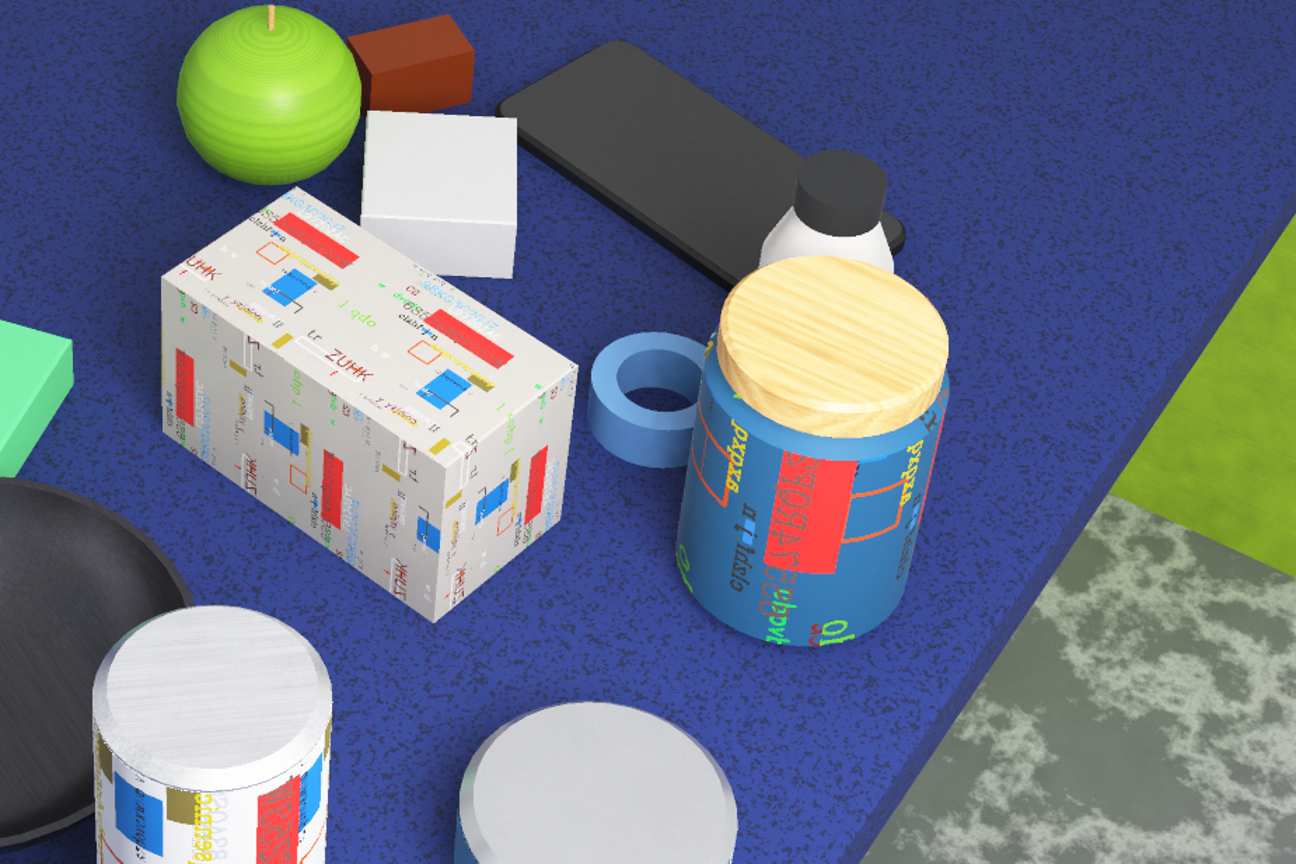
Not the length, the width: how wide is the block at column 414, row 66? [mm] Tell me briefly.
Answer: Around 48 mm across.
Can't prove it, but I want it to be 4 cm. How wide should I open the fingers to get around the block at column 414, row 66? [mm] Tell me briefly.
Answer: Something like 48 mm.
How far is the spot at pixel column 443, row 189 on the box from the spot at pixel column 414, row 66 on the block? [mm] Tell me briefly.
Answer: Straight line: 78 mm.
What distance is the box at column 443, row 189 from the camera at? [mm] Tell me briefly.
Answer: Depth: 1151 mm.
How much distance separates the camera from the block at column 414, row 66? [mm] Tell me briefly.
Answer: Estimated at 1210 mm.
